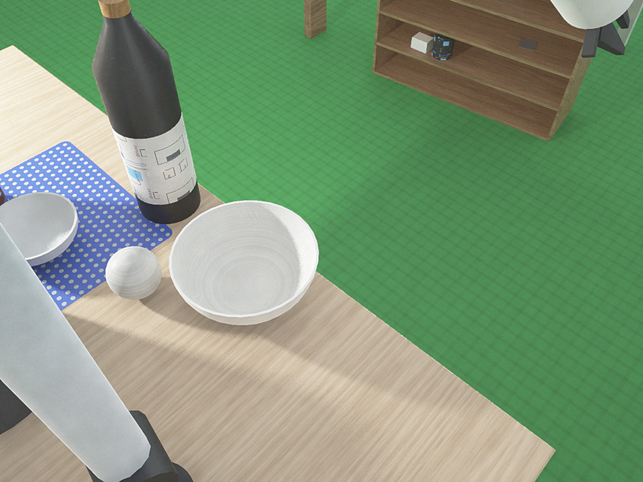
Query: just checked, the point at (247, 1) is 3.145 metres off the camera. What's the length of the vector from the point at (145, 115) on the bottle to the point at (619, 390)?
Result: about 1.569 metres
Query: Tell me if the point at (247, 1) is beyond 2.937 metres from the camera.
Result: yep
